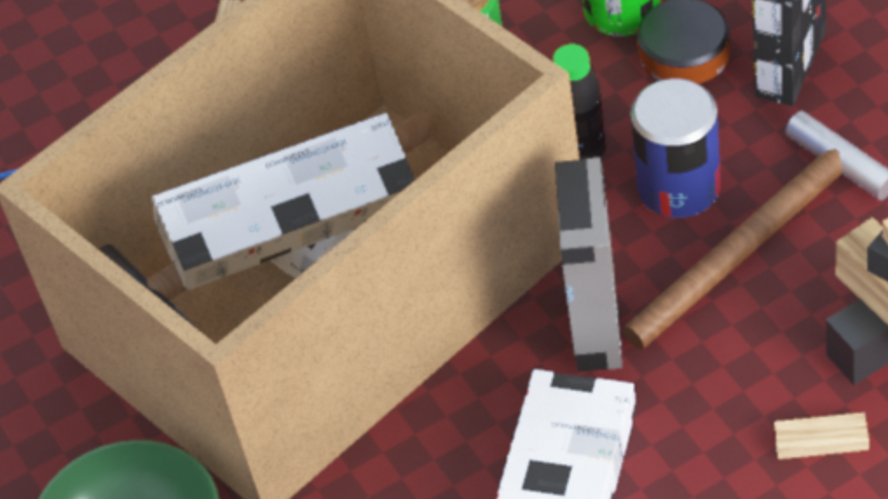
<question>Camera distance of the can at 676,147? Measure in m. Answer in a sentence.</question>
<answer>It's about 2.15 m away.</answer>
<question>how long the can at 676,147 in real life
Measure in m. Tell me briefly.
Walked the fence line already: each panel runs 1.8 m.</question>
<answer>Approximately 0.12 m.</answer>
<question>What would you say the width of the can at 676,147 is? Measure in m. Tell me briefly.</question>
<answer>Looks like 0.07 m.</answer>
